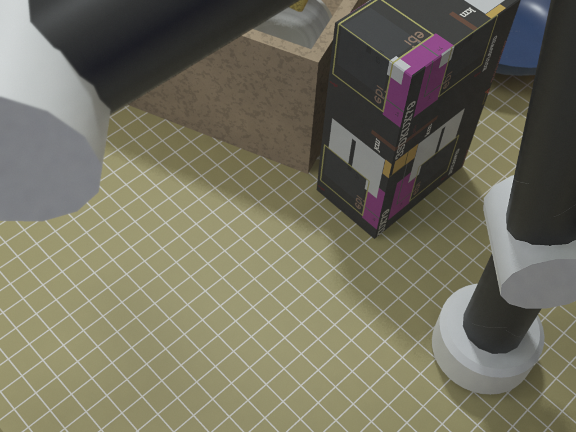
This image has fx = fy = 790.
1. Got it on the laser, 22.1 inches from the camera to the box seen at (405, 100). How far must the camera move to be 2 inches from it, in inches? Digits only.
20.1
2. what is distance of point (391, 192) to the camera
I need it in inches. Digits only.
26
